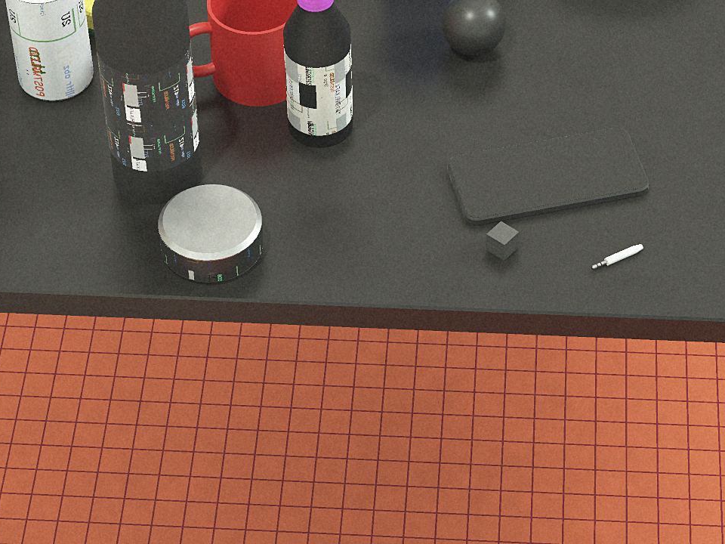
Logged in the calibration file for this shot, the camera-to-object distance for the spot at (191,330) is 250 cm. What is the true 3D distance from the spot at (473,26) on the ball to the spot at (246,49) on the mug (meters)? approximately 0.18 m
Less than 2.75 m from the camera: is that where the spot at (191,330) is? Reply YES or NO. YES
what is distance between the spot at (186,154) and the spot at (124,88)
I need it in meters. approximately 0.08 m
